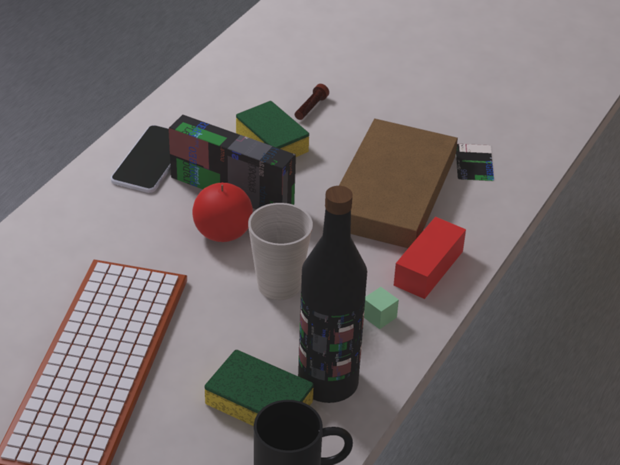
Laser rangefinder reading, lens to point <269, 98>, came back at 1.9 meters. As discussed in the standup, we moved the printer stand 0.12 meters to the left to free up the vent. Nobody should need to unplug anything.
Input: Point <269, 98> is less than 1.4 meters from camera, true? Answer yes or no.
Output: No.
